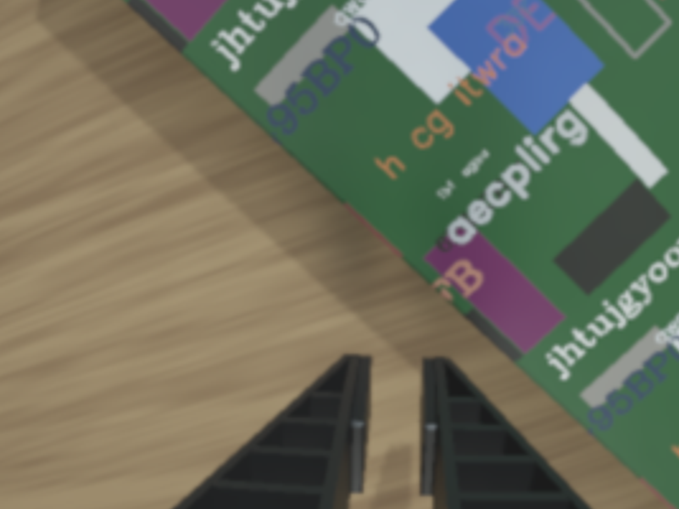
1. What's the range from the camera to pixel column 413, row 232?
152 millimeters
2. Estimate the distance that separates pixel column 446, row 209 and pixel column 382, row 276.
24 millimeters
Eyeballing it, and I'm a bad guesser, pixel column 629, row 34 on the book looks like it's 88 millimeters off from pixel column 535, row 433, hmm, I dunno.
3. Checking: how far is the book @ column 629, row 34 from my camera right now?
137 millimeters
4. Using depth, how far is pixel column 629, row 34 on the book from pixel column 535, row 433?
91 millimeters
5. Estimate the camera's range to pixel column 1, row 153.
167 millimeters
